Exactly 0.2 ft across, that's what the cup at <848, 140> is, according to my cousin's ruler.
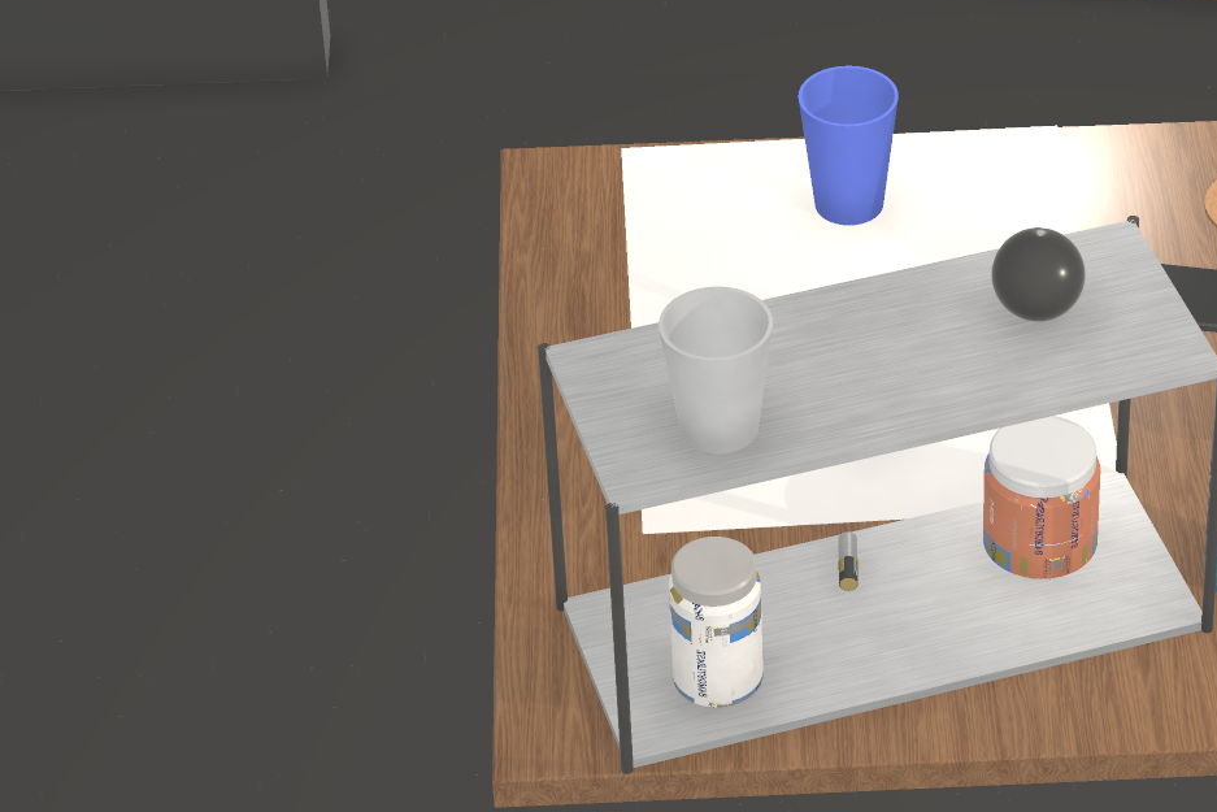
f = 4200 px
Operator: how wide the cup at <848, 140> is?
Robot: 0.2 ft
